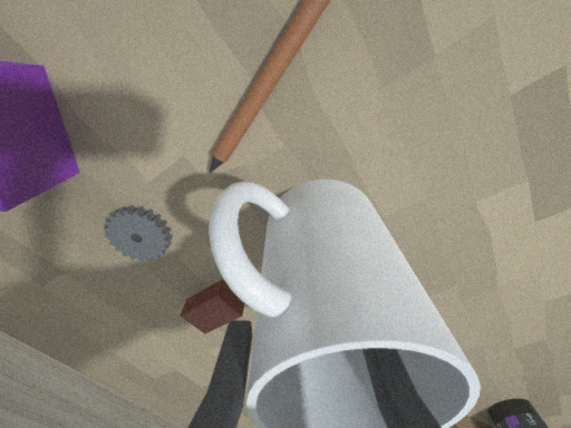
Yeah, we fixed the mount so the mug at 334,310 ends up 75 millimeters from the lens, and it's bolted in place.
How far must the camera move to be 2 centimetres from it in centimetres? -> 5.5 centimetres.
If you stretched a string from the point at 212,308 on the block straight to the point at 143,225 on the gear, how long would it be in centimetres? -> 7.8 centimetres.
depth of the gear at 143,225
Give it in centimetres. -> 16.5 centimetres.
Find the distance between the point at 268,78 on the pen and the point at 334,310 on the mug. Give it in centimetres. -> 10.6 centimetres.
